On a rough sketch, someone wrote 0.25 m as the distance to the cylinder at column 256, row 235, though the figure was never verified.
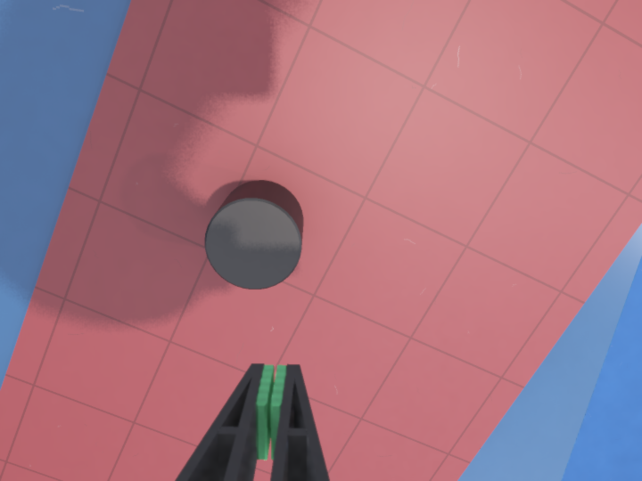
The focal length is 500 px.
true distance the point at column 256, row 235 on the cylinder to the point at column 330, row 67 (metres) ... 0.077
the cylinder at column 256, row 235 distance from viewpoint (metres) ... 0.191
